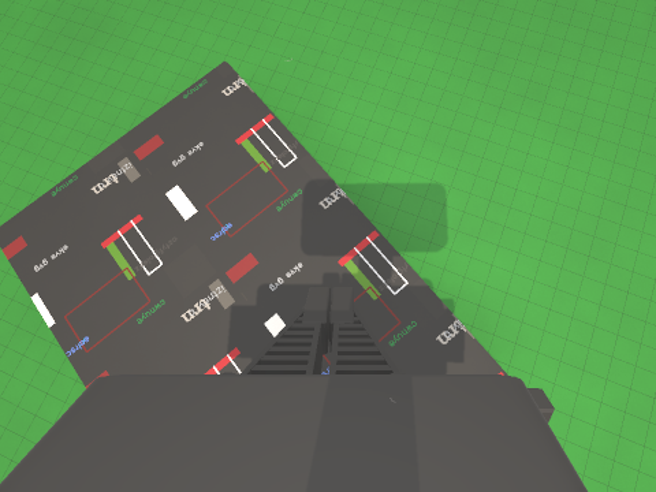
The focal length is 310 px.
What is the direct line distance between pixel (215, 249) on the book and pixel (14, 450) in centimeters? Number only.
14.9
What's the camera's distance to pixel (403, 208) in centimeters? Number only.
17
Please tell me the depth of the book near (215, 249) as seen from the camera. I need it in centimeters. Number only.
15.8
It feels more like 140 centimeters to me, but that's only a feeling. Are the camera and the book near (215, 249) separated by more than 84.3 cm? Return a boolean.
false
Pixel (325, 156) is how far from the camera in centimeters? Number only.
18.2
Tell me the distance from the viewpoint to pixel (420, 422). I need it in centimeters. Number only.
4.7
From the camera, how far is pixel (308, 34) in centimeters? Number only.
20
